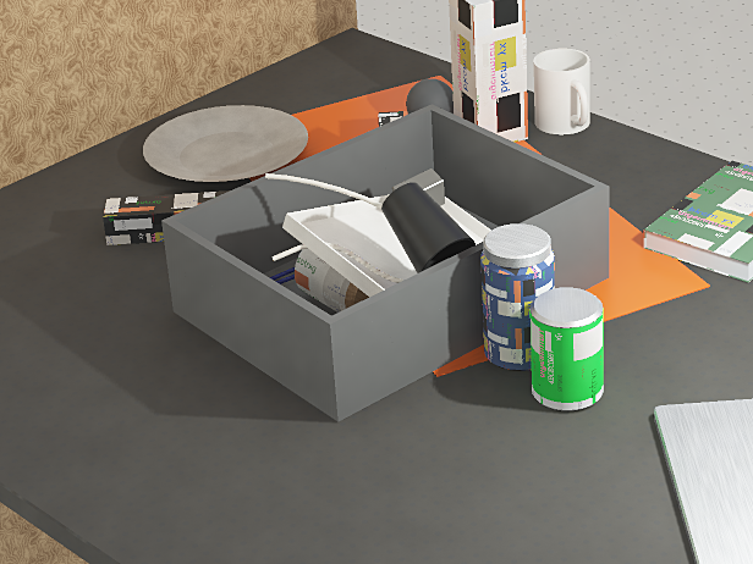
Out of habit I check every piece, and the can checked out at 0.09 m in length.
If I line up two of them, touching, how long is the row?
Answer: That comes to 0.18 m.
